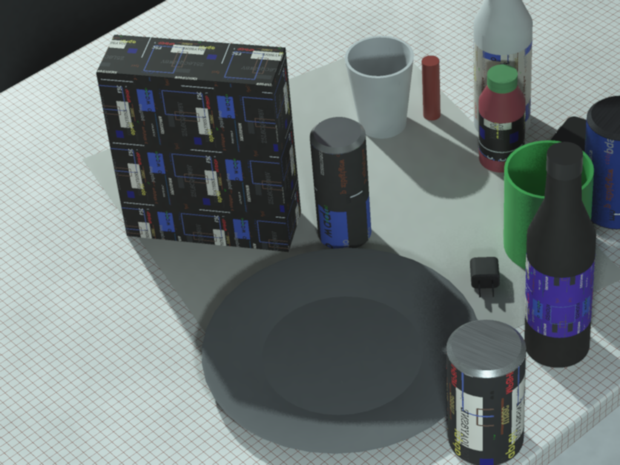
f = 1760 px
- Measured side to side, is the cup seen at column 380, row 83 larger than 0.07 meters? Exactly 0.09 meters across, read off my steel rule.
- yes
